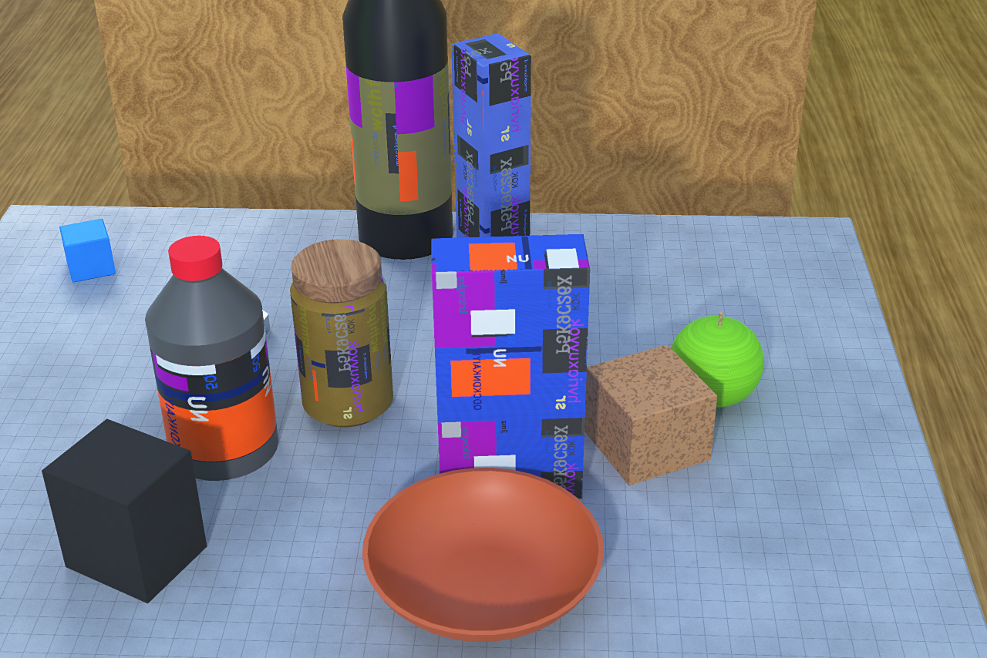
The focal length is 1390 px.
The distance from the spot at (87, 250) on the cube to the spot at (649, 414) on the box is 18 inches.
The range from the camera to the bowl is 32 inches.
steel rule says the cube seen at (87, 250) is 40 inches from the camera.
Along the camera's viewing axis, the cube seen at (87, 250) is 40 inches out.
